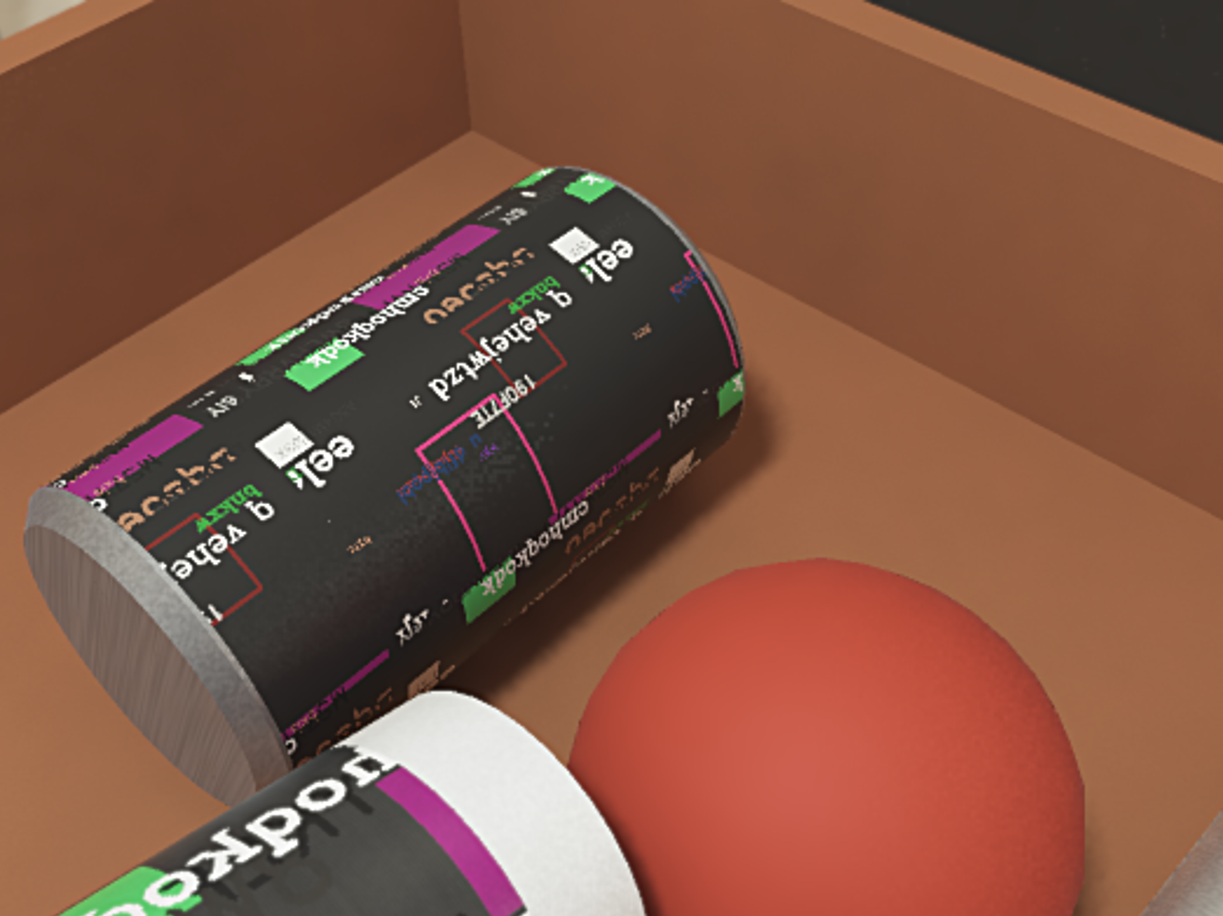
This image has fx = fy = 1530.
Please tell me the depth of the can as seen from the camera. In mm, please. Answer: 242 millimetres.
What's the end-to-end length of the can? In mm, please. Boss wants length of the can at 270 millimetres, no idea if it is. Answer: 130 millimetres.
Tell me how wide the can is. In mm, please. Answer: 63 millimetres.
